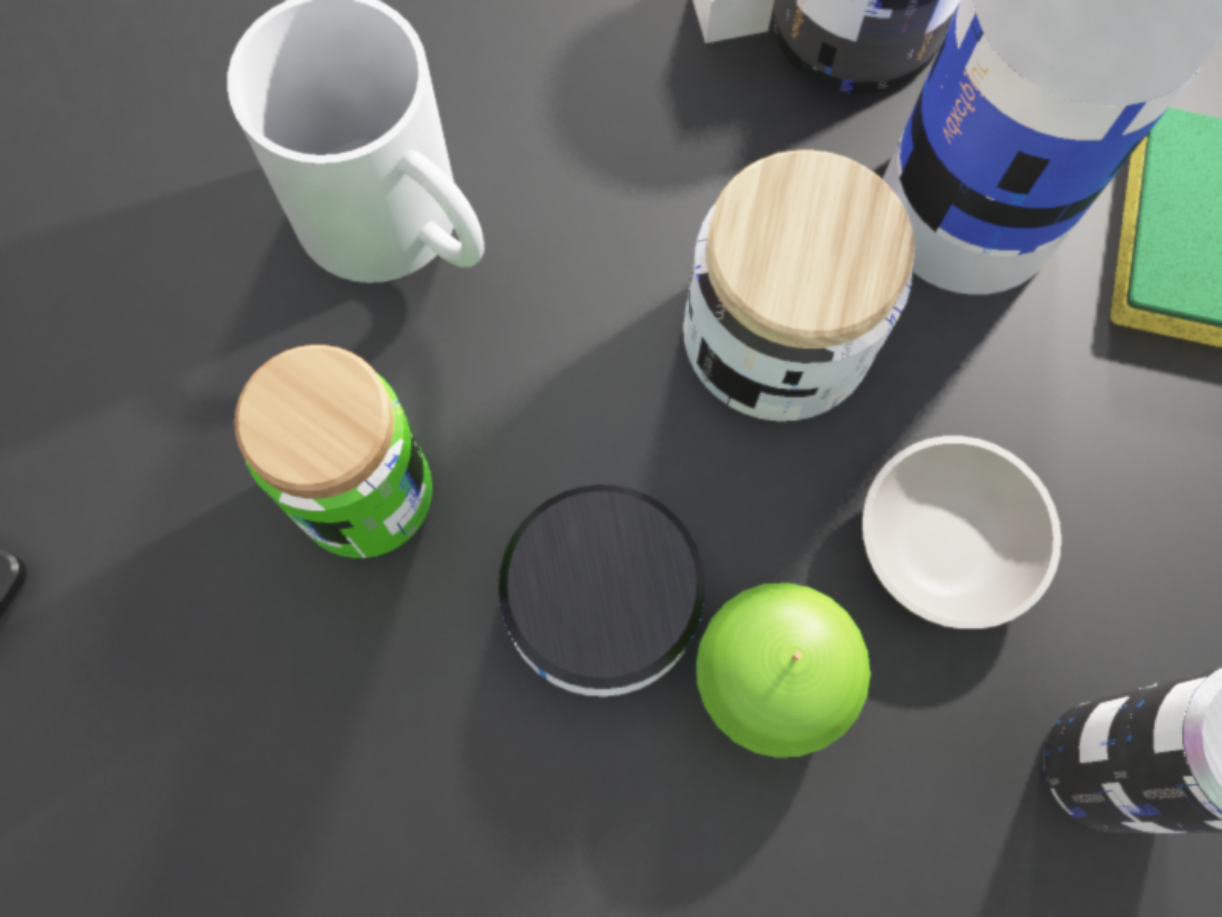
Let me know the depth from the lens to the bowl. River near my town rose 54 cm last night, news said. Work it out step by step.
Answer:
Physical size ≈ 8.1 cm
Opposite edges: (863, 531), (1059, 531)
Size in pixels = 1059 - 863 = 196 px
Focal length ≈ 1210 px
Depth = focal length * physical size / size in pixels = 1210 * 8.1 / 196 = 50.0 cm
